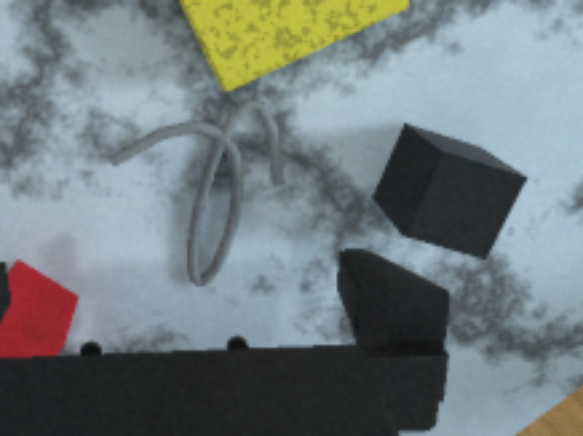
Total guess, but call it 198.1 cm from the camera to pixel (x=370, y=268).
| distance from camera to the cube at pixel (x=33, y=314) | 25.8 cm |
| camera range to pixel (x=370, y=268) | 16 cm |
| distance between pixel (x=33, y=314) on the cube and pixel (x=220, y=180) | 10.9 cm |
